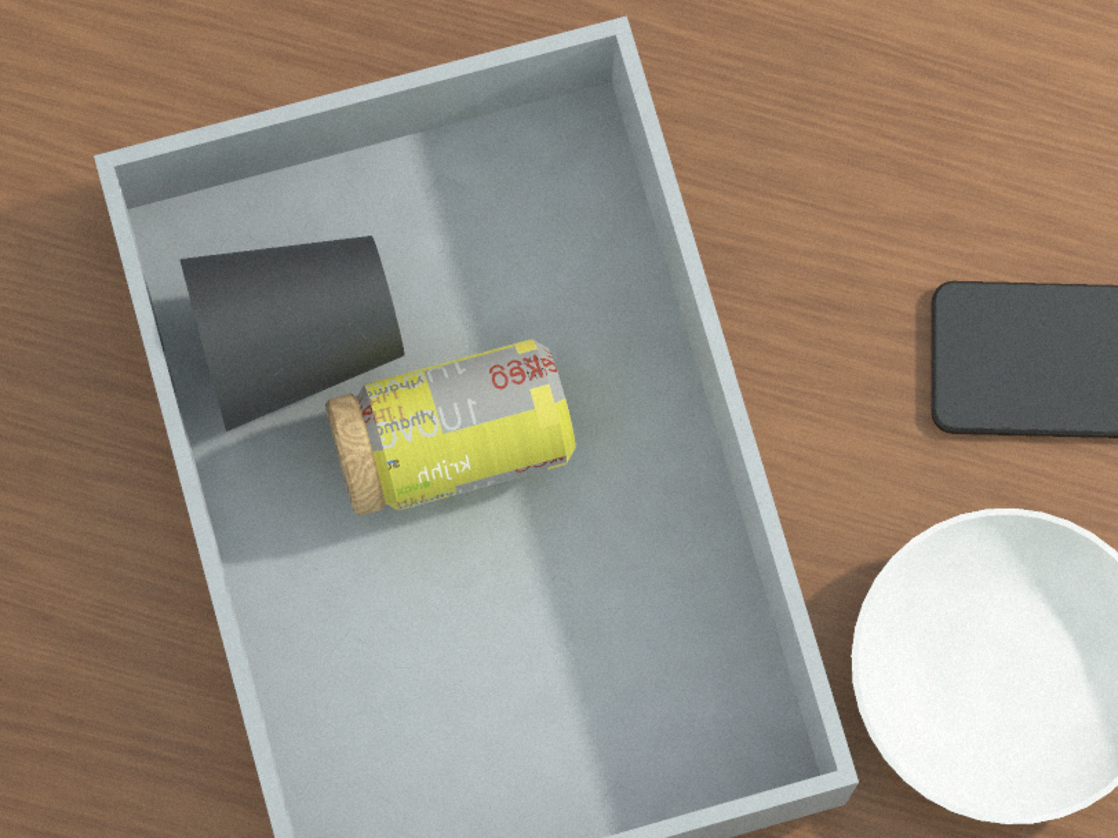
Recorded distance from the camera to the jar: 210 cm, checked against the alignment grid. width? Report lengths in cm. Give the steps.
Distance = 210.0 cm (from the question)
Edge pixels: (434, 365), (468, 490)
Apparent span = √((468 − 434)² + (490 − 365)²) = 130 px
Focal length ≈ 4000 px
Actual span = distance × apparent span / focal length = 210.0 × 130 / 4000 = 6.8 cm
